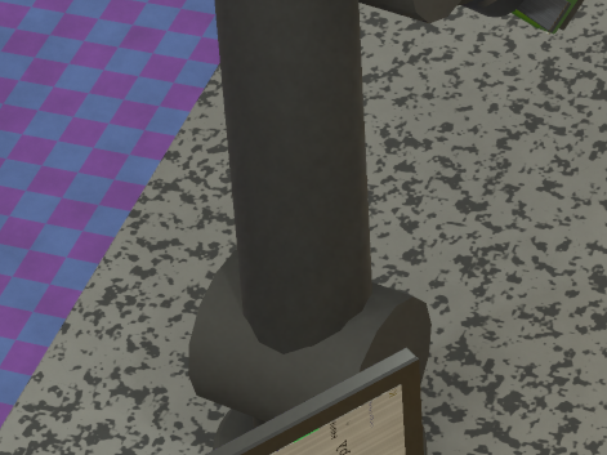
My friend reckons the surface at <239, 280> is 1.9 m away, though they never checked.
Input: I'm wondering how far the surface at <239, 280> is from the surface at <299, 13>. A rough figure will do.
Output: Approx. 0.2 m
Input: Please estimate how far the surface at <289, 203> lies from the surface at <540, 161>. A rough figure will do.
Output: Approx. 0.4 m
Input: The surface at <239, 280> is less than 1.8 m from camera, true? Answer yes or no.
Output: Yes
